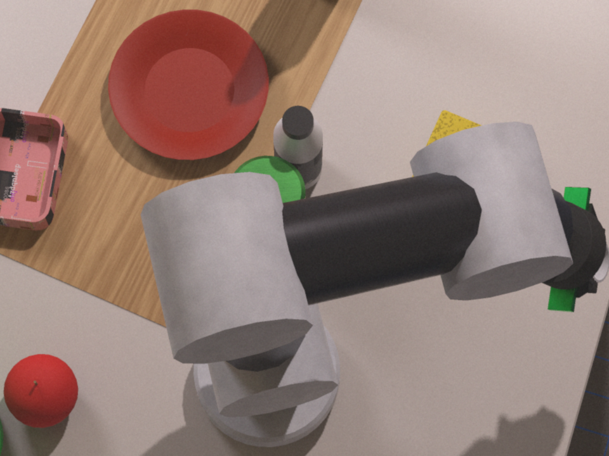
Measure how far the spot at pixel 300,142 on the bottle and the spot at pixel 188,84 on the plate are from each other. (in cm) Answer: 20 cm
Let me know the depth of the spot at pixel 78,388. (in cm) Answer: 184 cm
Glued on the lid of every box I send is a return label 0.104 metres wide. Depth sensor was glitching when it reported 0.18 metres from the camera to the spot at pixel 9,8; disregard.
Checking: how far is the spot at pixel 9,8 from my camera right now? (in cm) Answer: 199 cm
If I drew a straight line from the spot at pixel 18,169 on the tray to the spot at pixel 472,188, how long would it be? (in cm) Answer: 59 cm
